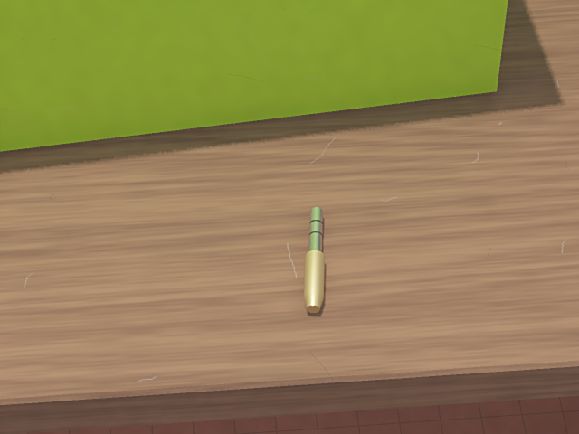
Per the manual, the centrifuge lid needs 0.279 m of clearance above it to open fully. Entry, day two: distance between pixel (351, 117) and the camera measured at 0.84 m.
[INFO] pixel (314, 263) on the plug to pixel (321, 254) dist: 0.007 m
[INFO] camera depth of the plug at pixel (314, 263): 0.769 m
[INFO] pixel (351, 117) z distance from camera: 0.84 m
